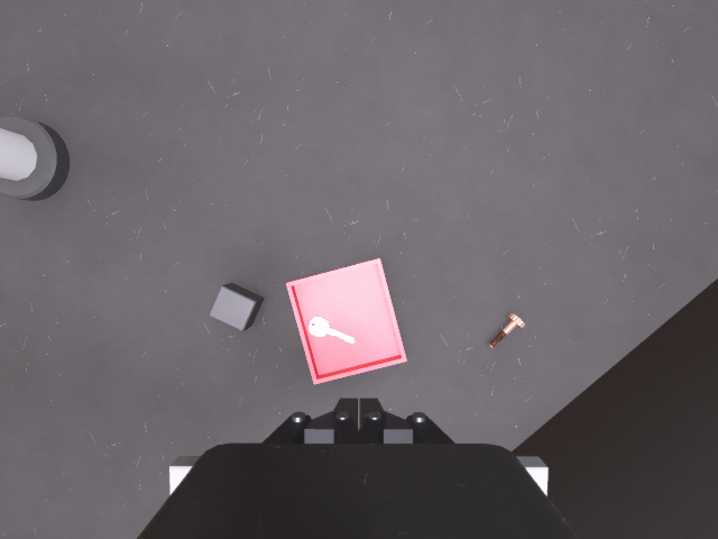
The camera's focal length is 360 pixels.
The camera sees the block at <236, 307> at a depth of 0.379 m.
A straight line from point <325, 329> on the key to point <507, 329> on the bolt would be 0.201 m long.
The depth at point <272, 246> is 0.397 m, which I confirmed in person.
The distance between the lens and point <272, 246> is 0.397 m.
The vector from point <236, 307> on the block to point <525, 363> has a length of 0.321 m.
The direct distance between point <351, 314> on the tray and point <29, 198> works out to 0.371 m.
